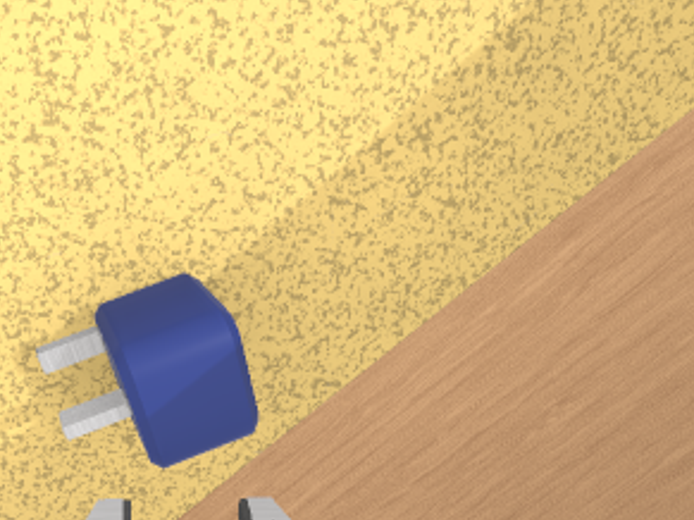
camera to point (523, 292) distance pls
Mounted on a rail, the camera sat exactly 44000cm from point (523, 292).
It looks closer to 145.4cm, so I'd double-check that 44000cm.
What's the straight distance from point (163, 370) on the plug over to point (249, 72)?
around 7.8cm
